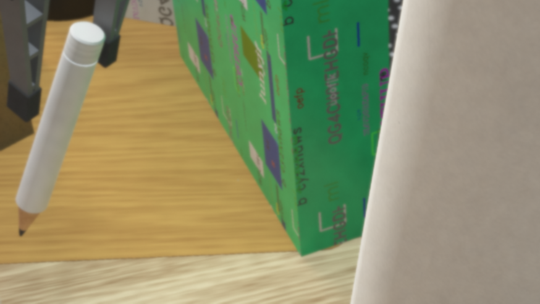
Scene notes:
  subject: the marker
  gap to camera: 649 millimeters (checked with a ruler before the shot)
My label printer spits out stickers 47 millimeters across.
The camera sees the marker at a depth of 649 millimeters.
